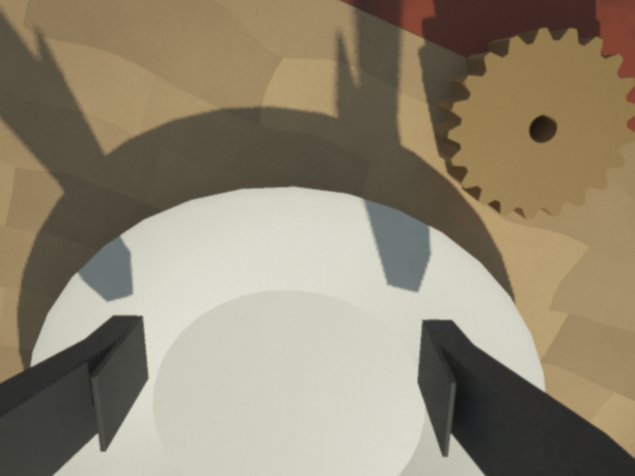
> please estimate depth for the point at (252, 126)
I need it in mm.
163mm
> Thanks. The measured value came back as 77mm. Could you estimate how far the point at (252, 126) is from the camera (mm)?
77mm
